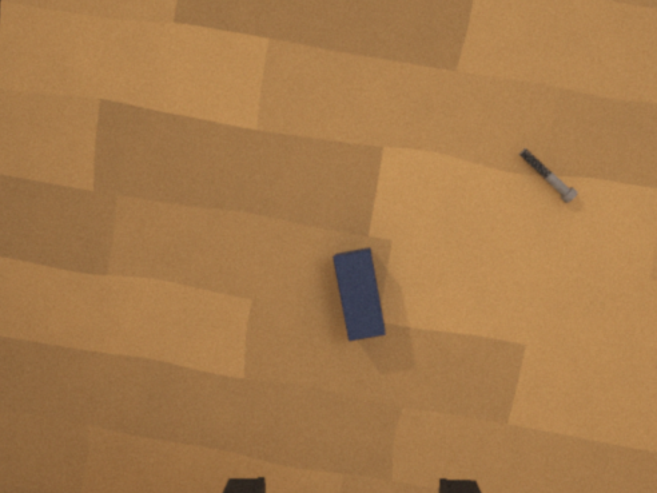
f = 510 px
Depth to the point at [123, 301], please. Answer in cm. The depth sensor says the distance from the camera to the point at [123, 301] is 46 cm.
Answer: 46
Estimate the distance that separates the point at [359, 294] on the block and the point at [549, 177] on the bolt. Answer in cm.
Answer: 18.3
